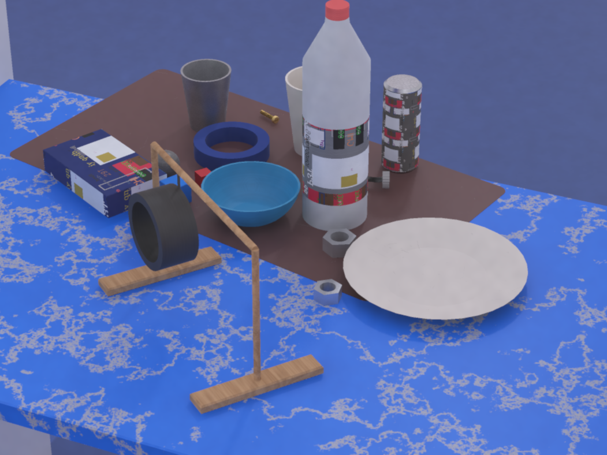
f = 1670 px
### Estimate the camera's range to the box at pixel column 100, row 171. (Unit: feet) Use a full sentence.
In camera coordinates, the box at pixel column 100, row 171 has a depth of 7.6ft.

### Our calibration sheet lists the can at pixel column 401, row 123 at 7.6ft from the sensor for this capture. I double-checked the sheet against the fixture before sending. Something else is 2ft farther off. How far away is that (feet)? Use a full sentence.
It works out to 9.6ft.

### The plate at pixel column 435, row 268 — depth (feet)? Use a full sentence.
The range from the camera to the plate at pixel column 435, row 268 is 7.1ft.

